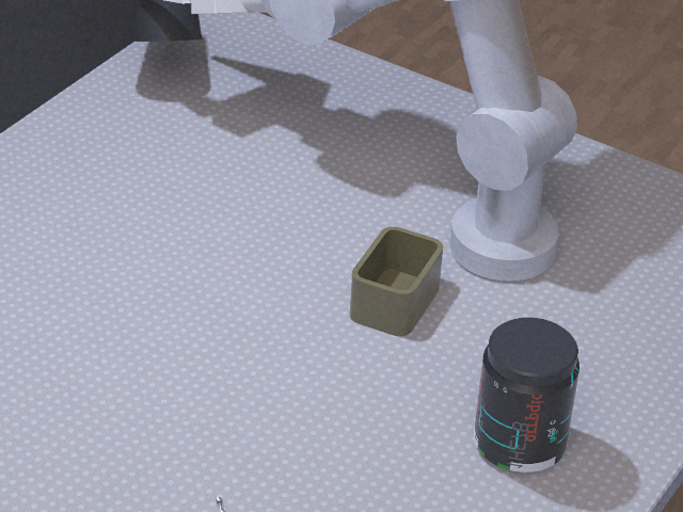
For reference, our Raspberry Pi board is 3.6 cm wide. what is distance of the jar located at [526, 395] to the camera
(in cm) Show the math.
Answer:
Physical span ≈ 8.3 cm
Endpoints: (480, 388), (573, 400)
Span in the image = √((573 − 480)² + (400 − 388)²) = 94 px
Focal length ≈ 1810 px
Depth = focal length × physical span ÷ span in the image = 1810 × 8.3 ÷ 94 = 159.8 cm
